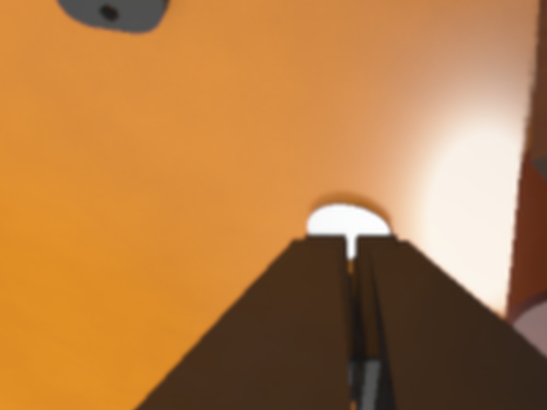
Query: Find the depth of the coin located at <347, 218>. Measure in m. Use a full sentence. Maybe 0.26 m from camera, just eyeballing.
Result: The camera depth at the coin located at <347, 218> is 0.19 m.
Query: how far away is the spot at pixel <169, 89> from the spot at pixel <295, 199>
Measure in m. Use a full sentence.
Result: Between the spot at pixel <295, 199> and the spot at pixel <169, 89>, the distance is 0.04 m.
